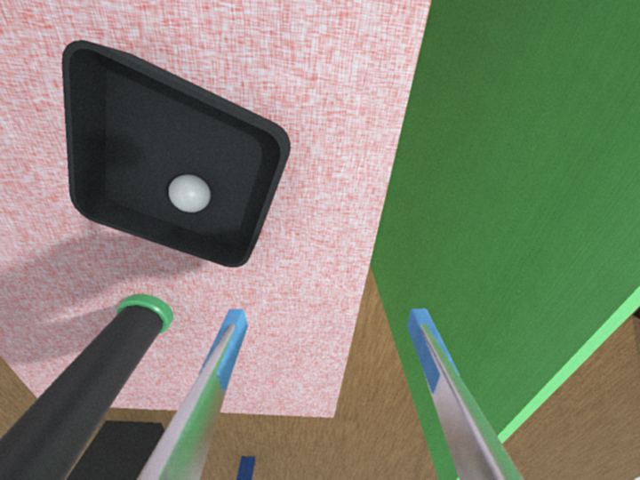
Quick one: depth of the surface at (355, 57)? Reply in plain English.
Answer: The z-distance from the camera to the surface at (355, 57) is 26.6 centimeters.
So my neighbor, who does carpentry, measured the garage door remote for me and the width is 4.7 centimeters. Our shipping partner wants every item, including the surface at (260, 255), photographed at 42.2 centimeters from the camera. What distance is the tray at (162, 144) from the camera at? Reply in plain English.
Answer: The tray at (162, 144) sits 30.6 centimeters from the camera.
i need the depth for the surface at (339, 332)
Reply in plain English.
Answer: The camera depth at the surface at (339, 332) is 48.1 centimeters.
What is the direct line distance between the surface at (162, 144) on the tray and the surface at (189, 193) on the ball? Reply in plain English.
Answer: The segment joining the surface at (162, 144) on the tray and the surface at (189, 193) on the ball has a length of 7.9 centimeters.
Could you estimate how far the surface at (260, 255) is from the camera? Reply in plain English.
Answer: The depth of the surface at (260, 255) is 39.2 centimeters.
